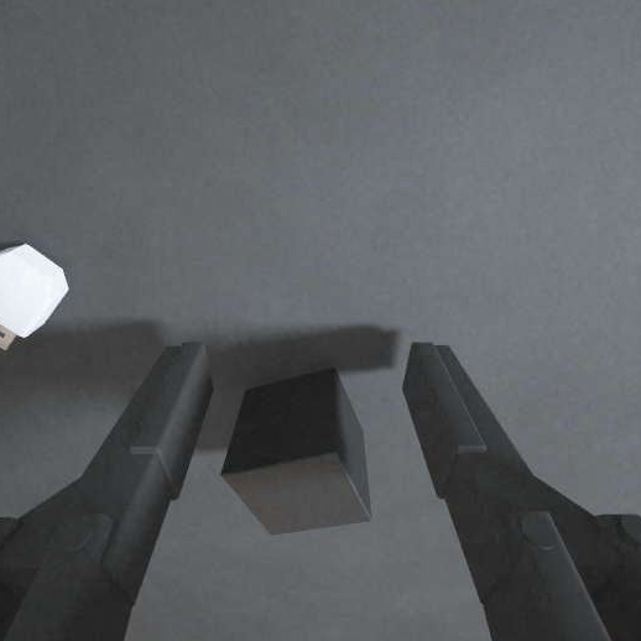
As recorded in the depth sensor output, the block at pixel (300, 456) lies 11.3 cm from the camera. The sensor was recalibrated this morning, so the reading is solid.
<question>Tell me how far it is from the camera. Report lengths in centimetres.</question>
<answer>11.3 cm</answer>
